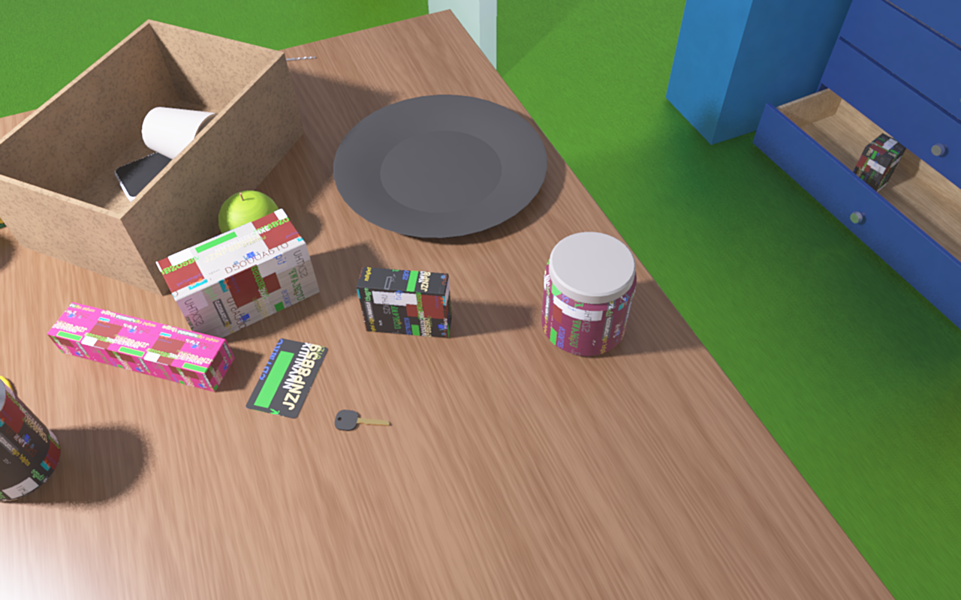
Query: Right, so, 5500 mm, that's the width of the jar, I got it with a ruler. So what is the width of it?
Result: That 5500 mm doesn't fit this picture. I'd estimate 84 mm.
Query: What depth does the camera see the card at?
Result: 754 mm
